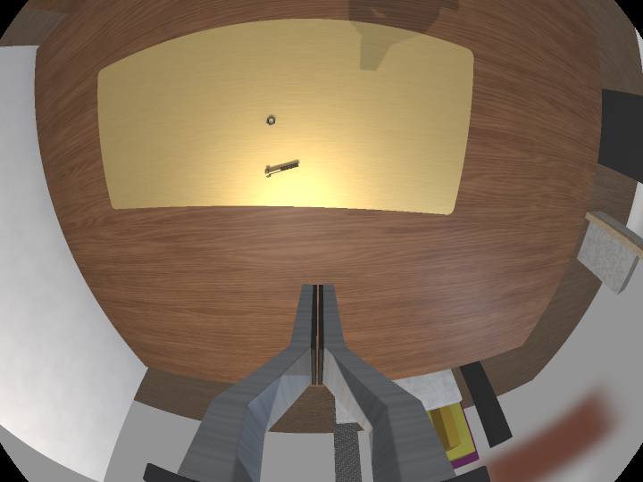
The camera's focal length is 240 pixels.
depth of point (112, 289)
39 centimetres
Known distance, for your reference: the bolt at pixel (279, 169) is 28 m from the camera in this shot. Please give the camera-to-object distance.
About 28 centimetres, going by the photo. Is 28 m a typo?
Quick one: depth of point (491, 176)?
28 centimetres
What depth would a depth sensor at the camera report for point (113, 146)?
25 centimetres
